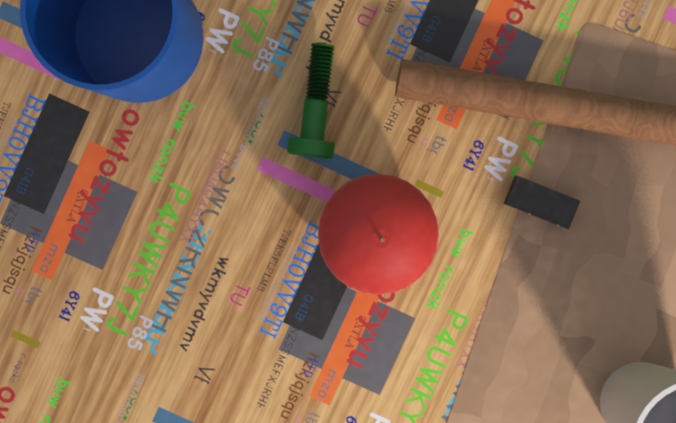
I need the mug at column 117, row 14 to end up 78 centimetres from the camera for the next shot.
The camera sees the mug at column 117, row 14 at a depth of 56.1 centimetres.
